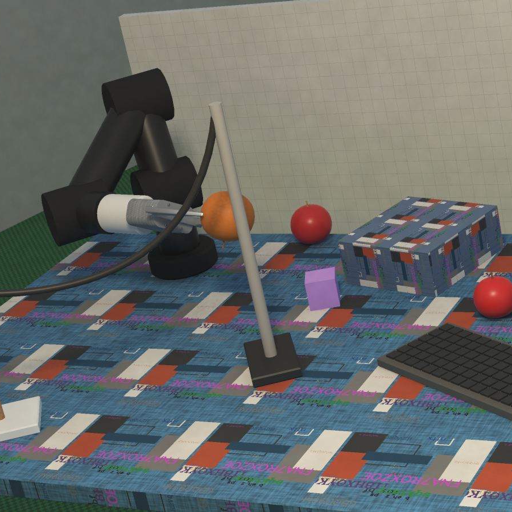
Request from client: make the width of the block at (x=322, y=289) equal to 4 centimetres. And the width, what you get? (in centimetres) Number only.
5
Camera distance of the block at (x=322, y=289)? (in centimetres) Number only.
230
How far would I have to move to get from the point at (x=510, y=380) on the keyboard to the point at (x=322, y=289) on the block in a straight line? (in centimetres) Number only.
43
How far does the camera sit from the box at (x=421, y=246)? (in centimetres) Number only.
228
